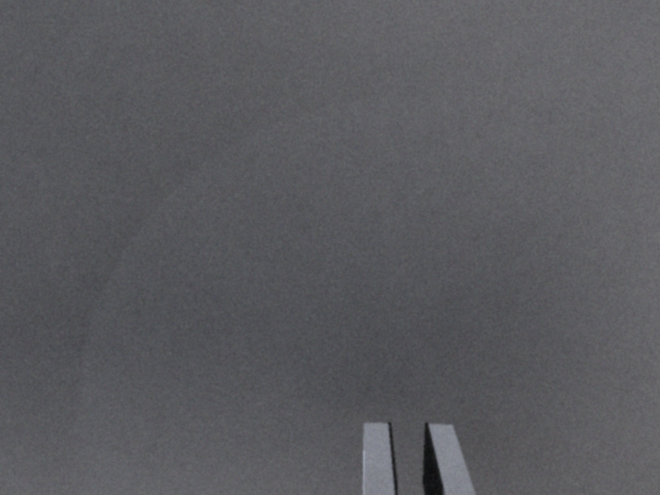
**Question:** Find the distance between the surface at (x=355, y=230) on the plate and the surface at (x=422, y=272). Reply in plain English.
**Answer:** approx 1.8 centimeters

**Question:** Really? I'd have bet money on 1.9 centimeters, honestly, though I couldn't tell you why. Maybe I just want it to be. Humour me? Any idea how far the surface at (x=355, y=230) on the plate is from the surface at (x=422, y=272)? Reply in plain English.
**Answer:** ~1.8 centimeters

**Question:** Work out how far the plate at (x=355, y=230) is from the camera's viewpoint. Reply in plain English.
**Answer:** Roughly 11.9 centimeters from the viewpoint.

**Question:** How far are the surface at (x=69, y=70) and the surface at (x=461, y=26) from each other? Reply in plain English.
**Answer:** The distance is about 7.7 centimeters.

